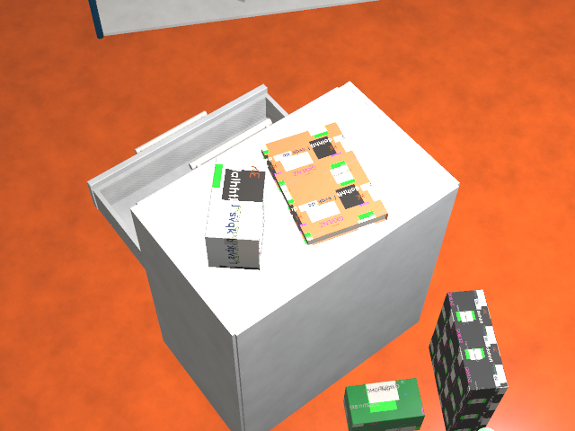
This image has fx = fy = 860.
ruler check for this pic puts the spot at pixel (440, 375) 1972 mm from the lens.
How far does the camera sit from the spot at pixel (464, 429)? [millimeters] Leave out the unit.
1920
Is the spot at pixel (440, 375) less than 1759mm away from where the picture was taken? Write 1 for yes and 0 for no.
0
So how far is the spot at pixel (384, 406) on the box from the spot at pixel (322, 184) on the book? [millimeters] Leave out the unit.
576
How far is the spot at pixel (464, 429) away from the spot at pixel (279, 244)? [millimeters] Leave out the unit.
689
